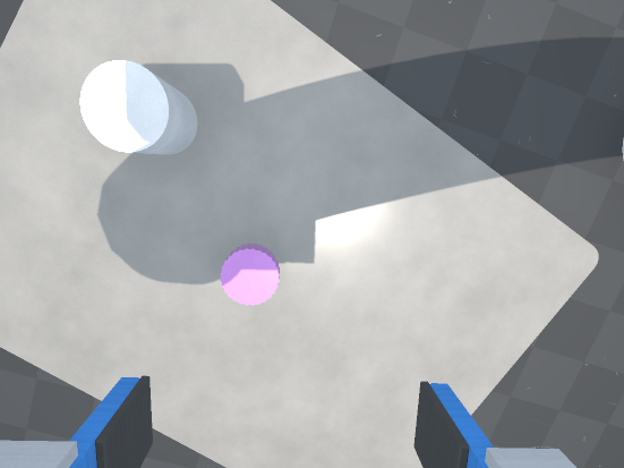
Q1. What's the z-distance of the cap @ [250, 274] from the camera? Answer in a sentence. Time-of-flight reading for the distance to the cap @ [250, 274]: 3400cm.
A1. I think there's been a mix-up: it looks like 33.5cm, not 3400cm.

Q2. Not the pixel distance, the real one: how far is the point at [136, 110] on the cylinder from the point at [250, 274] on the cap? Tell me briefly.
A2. approx 14.7cm

